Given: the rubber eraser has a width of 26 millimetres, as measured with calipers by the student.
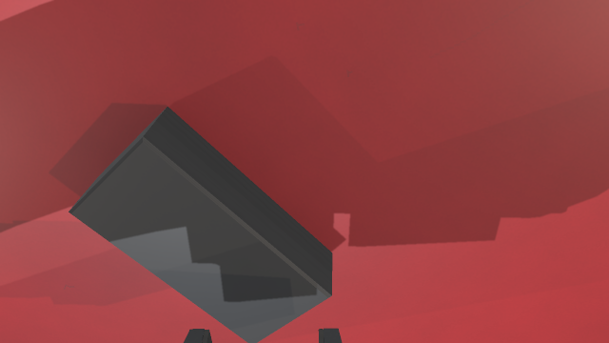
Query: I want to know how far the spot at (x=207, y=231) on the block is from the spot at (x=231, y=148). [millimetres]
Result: They're about 29 millimetres apart.
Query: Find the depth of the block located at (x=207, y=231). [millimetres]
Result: Roughly 142 millimetres.
